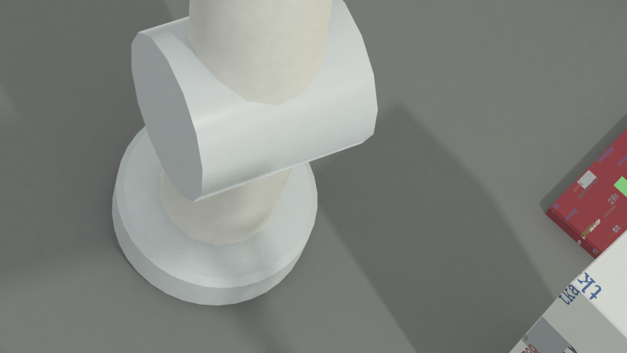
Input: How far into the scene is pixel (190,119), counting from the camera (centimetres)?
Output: 80.2
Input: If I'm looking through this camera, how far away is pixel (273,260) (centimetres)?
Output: 95
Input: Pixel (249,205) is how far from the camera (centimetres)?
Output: 90.5
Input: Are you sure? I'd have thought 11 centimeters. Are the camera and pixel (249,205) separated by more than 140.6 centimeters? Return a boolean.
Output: false
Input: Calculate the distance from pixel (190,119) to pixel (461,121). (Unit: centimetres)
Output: 28.4
